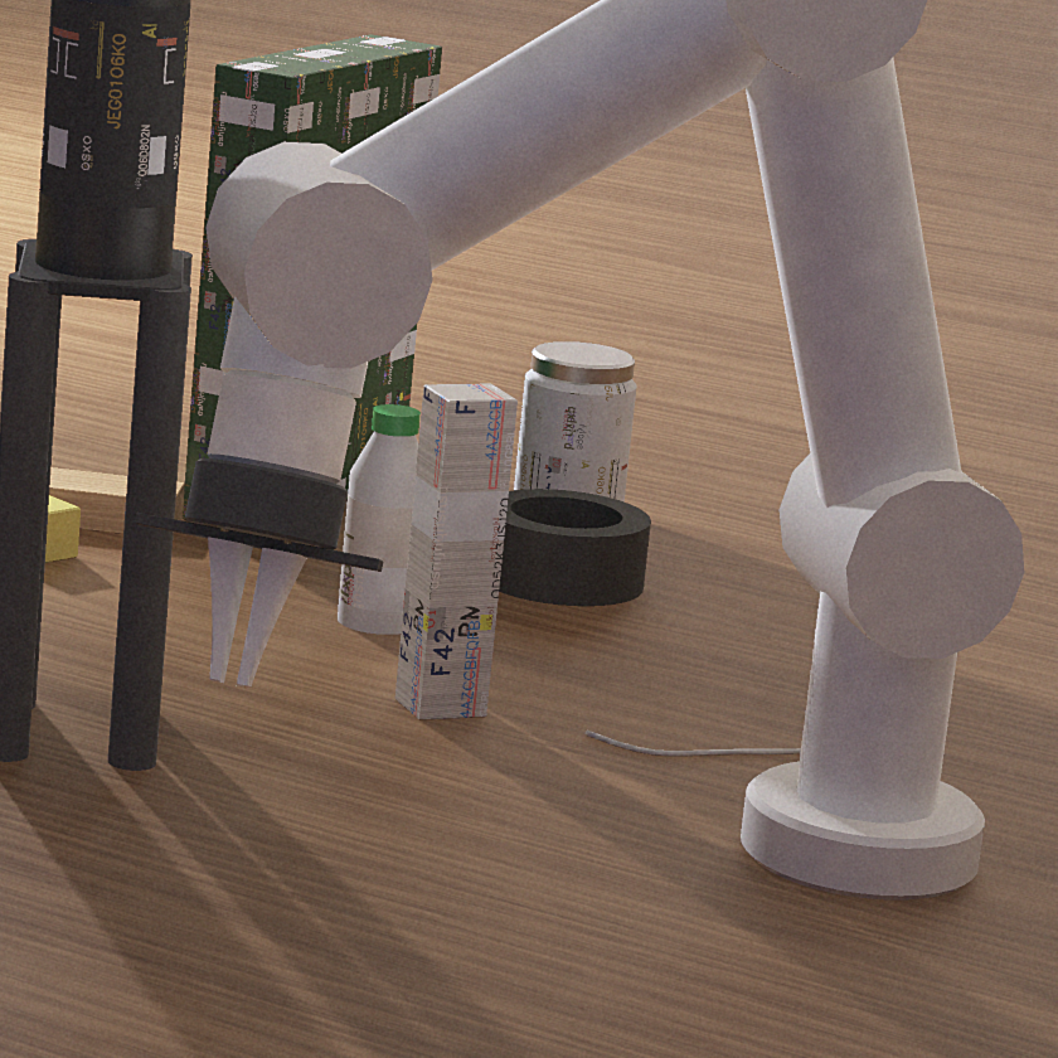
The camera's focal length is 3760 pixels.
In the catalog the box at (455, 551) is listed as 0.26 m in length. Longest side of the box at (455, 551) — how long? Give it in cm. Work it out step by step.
Real span ≈ 26.0 cm, as given
So the length is 26.0 cm.
